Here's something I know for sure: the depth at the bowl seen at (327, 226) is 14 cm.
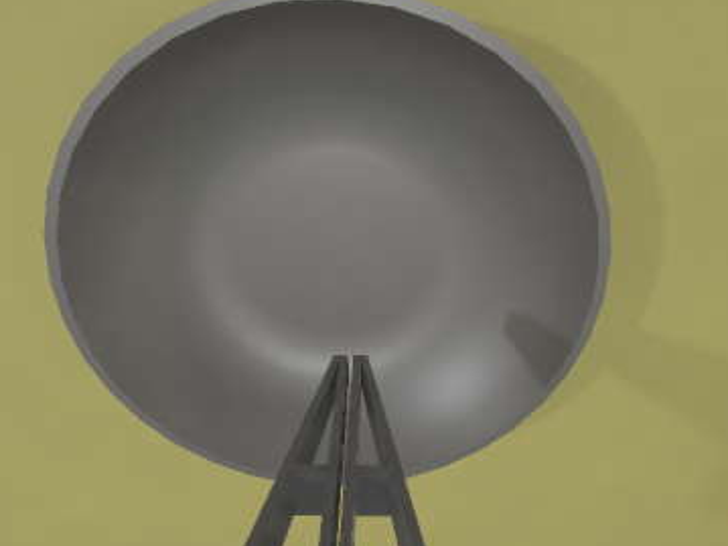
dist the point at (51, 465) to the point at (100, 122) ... 12.7 cm.
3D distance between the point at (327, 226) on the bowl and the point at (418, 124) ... 3.4 cm.
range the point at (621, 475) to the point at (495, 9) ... 15.3 cm.
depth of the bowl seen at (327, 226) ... 14 cm.
